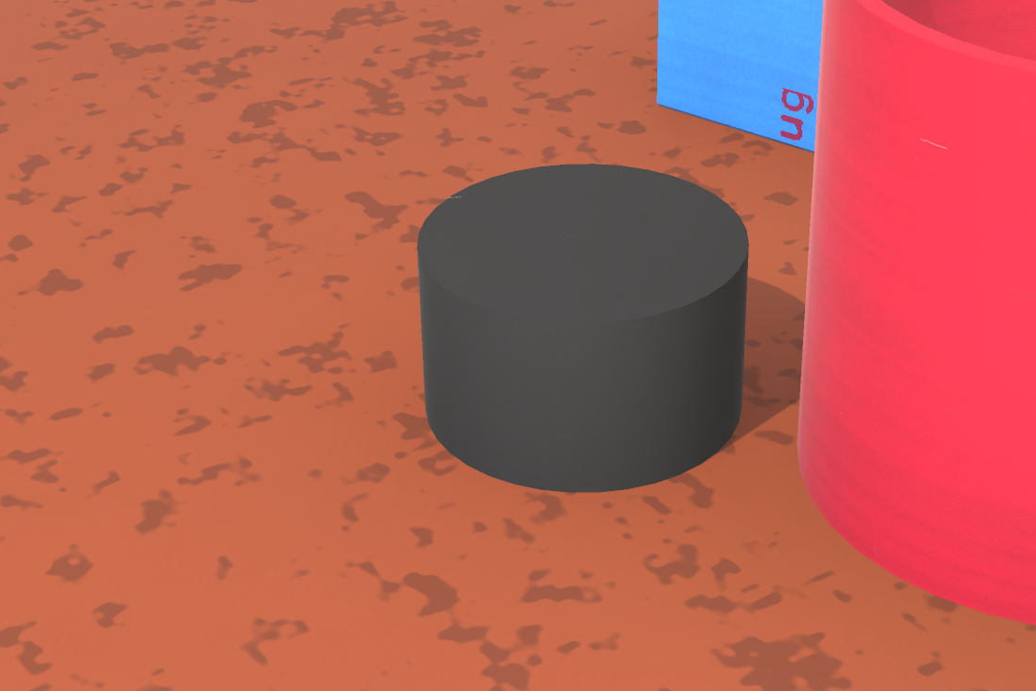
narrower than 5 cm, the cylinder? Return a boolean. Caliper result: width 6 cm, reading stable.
False
